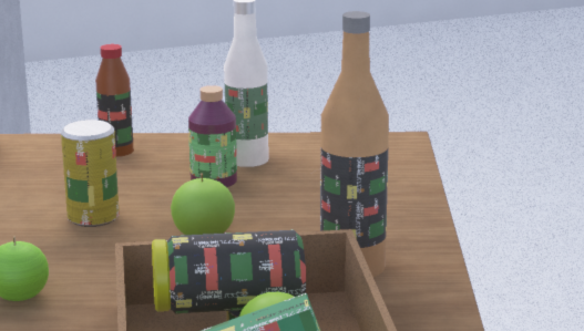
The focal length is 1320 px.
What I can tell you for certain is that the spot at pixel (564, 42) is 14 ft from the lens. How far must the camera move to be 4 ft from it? That would be 10 ft.
